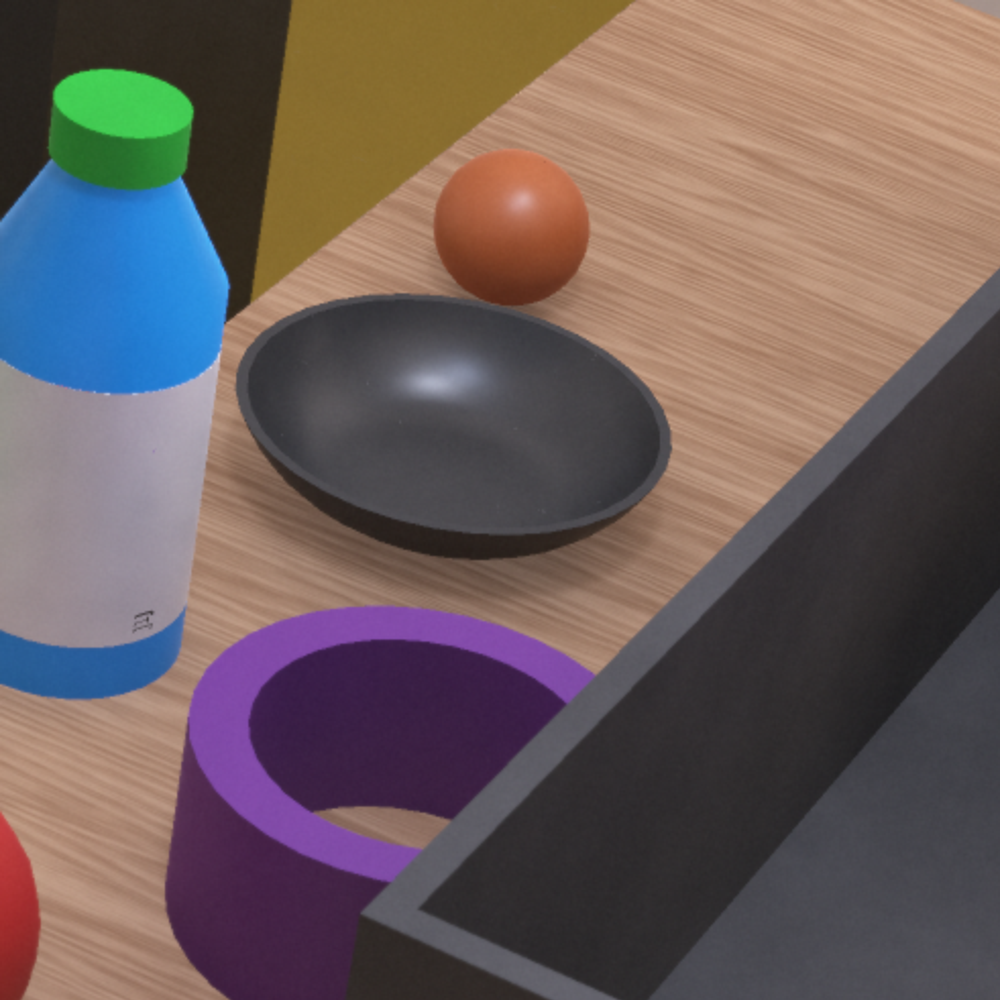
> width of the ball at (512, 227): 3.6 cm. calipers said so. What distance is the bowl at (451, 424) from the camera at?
96.6 cm
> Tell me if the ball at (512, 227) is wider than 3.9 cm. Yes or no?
no
